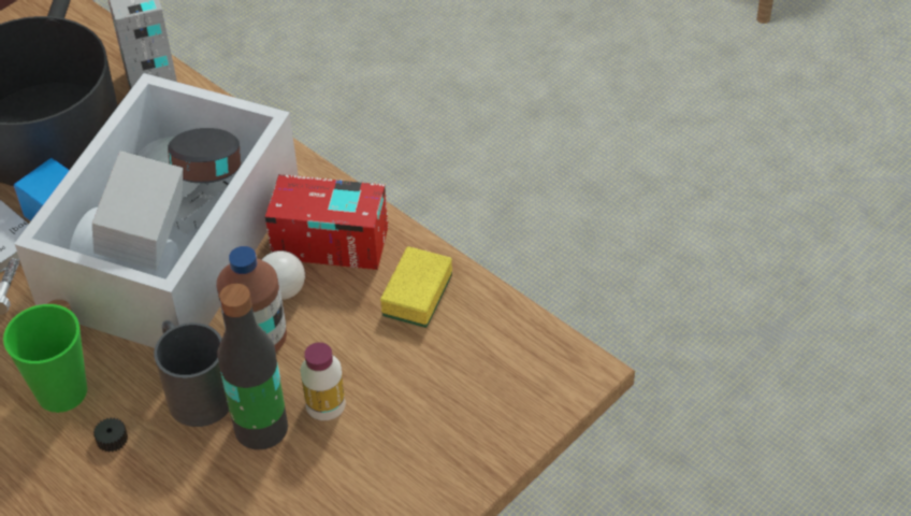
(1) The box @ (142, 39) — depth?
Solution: 2.02 m
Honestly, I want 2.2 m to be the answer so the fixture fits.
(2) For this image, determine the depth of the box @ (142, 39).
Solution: 2.02 m
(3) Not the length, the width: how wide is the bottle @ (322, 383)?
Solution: 0.04 m
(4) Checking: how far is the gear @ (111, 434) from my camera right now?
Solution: 1.77 m
